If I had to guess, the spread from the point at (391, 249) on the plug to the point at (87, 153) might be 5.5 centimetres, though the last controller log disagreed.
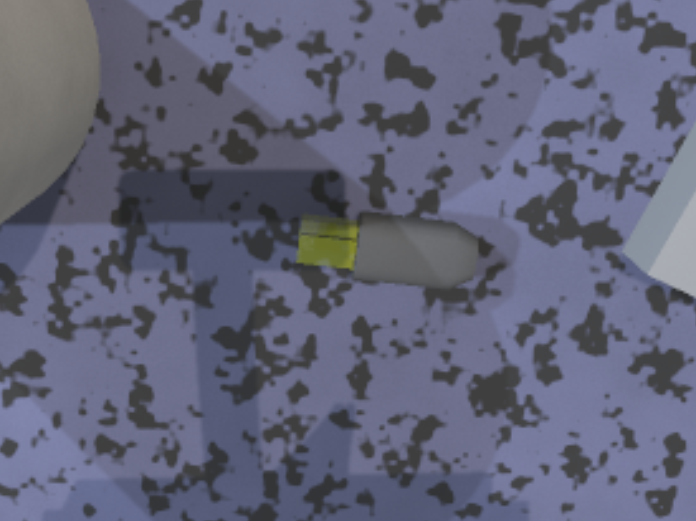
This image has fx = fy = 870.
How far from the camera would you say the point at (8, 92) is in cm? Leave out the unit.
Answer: 15.8
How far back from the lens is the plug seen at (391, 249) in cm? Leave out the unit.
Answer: 22.2
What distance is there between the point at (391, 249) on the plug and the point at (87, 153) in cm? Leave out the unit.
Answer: 8.3
